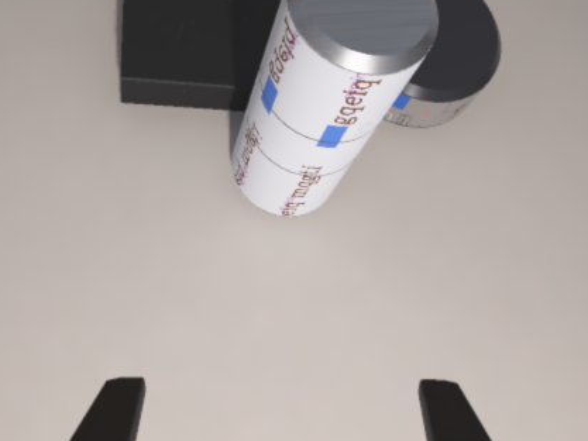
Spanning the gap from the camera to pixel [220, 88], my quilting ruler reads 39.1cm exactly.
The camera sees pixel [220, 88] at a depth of 39.1cm.
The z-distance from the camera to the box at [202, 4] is 40.6cm.
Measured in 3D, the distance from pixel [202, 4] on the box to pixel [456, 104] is 15.8cm.
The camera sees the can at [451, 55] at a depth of 41.6cm.
